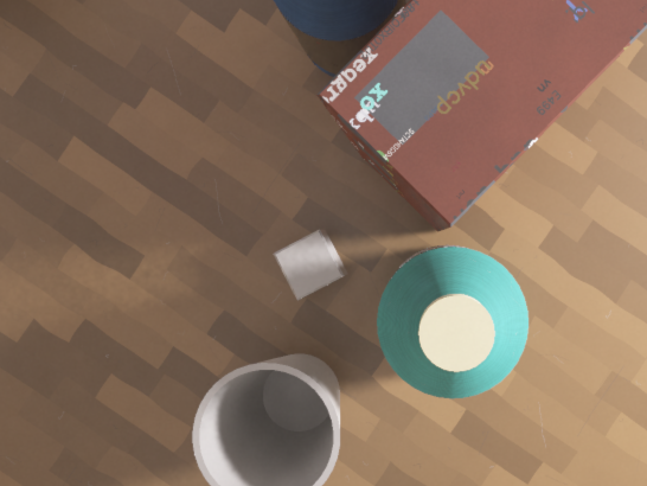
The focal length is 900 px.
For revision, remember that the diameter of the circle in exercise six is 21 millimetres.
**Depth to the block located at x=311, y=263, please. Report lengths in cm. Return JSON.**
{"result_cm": 48.1}

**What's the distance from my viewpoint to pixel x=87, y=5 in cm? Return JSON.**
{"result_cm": 52.2}

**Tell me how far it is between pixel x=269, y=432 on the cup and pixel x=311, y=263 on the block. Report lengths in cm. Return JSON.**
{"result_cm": 9.4}

